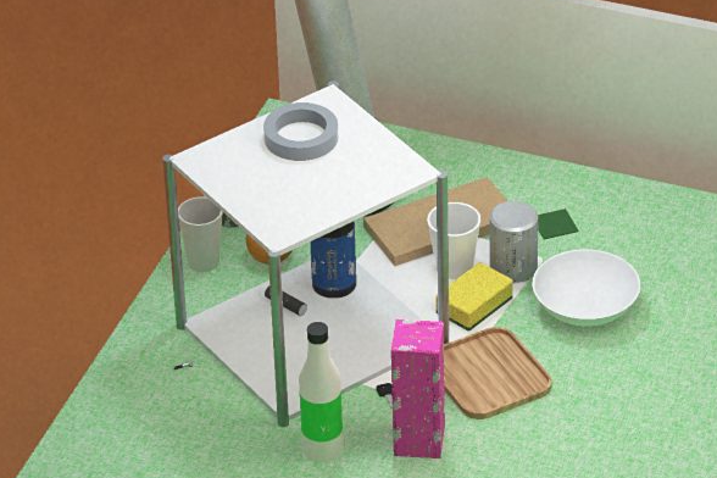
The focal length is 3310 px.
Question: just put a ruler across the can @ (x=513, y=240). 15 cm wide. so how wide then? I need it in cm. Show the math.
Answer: Real size ≈ 15.0 cm (from the question)
So the width is 15.0 cm.
